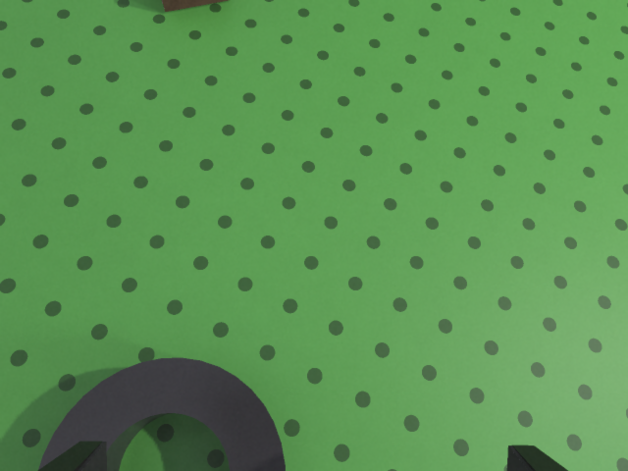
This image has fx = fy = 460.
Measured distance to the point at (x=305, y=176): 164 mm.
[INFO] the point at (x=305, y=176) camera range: 164 mm.
